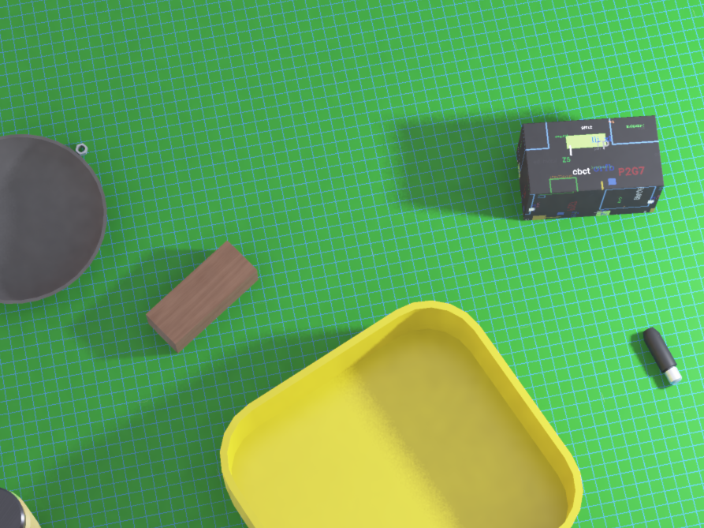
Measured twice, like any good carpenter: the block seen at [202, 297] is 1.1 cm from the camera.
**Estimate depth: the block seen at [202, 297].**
I think there's been a mix-up: it looks like 185 cm, not 1.1 cm.

